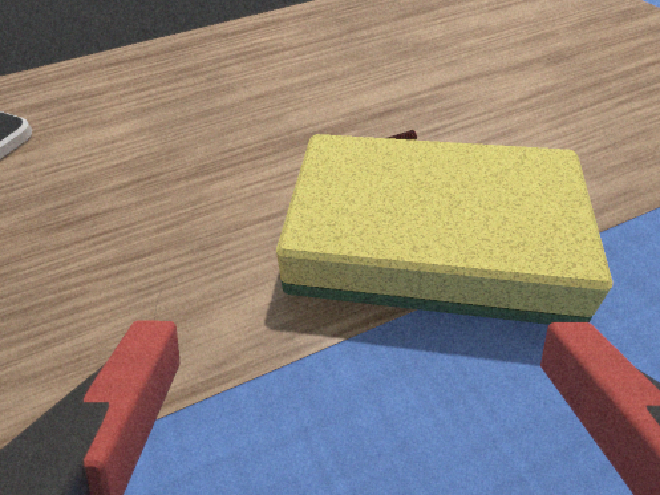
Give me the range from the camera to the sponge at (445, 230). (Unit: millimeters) Around 178 millimeters.
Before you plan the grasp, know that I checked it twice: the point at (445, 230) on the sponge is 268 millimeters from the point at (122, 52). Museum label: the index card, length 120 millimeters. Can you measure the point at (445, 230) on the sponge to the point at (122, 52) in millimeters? 268 millimeters.
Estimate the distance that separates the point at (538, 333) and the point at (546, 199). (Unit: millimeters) Around 49 millimeters.
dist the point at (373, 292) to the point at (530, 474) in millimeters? Around 73 millimeters.
